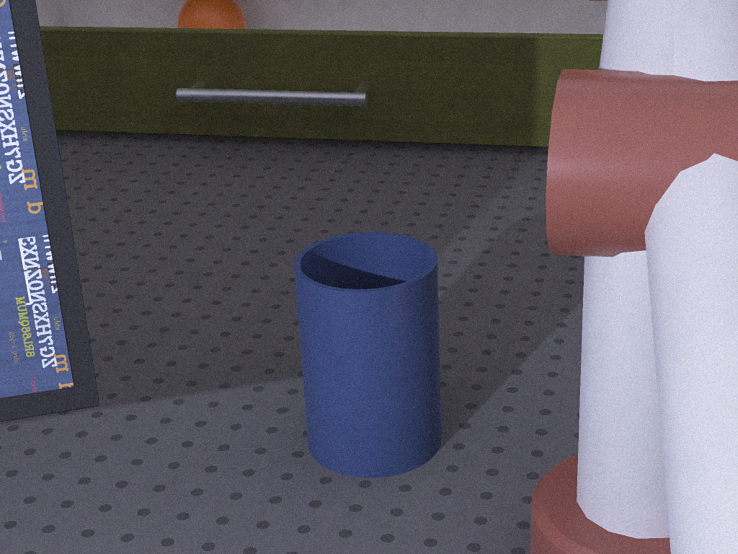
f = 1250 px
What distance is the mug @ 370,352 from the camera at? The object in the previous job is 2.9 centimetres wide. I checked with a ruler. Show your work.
True size ≈ 12.4 cm
Edge pixels: (364, 231), (373, 476)
Size in the image = √((373 - 364)² + (476 - 231)²) = 245 px
Distance = focal length × true size / size in the image = 1250 × 12.4 / 245 = 63.3 cm
